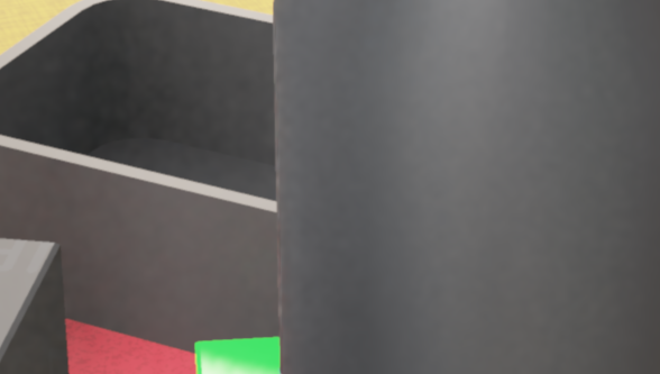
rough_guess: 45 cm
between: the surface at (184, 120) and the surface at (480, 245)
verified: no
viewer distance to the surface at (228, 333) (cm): 75.9
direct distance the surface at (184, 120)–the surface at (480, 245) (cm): 47.6
